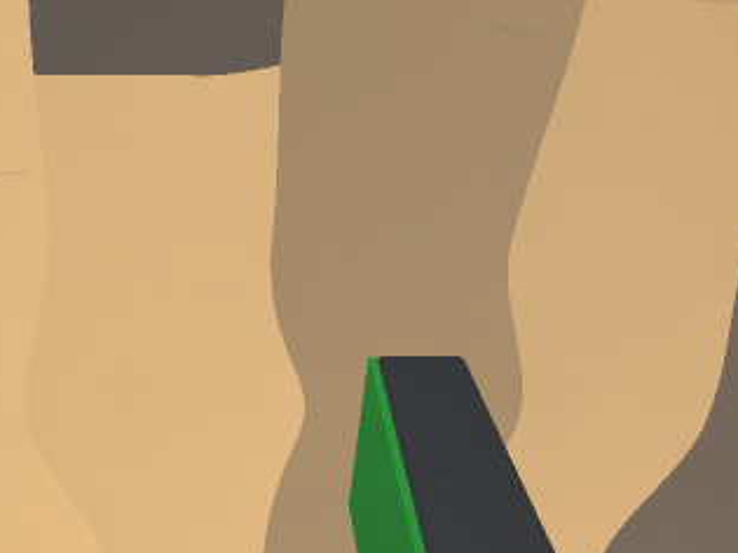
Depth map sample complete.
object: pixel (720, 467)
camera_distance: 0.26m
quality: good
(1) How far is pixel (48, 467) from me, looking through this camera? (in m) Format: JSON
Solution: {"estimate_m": 0.23}
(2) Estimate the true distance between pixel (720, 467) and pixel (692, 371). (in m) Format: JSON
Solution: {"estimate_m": 0.03}
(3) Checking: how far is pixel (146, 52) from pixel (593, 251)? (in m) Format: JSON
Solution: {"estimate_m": 0.09}
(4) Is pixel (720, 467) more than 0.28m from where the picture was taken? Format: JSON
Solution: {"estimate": false}
